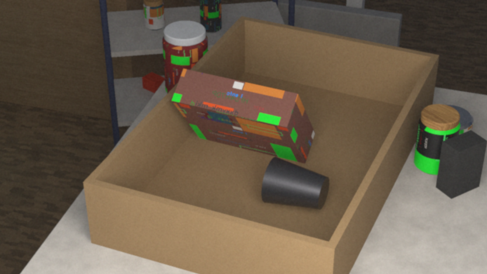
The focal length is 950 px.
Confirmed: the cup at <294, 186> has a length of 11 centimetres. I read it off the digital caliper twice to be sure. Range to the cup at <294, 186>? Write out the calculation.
Physical size = 11.0 cm (from the question)
Edge pixels: (264, 177), (326, 198)
Size in the image = sqrt((326 - 264)^2 + (198 - 177)^2) = 65 px
Depth = focal length * physical size / size in the image = 950 * 11.0 / 65 = 160.8 cm
